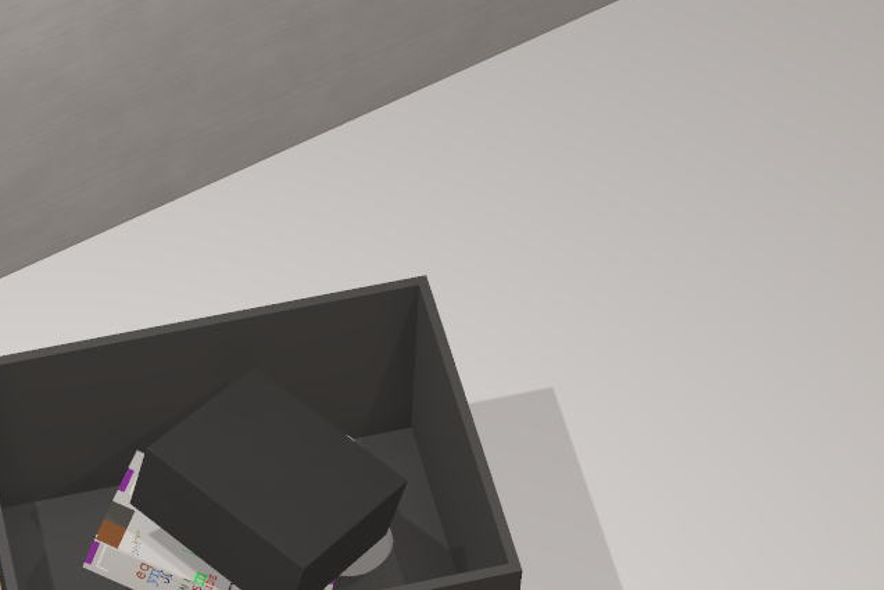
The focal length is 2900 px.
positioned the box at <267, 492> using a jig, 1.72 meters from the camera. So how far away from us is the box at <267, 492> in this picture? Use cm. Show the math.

Depth ≈ 172.0 cm (your figure)
There's nothing to calculate: the depth is 172.0 cm.
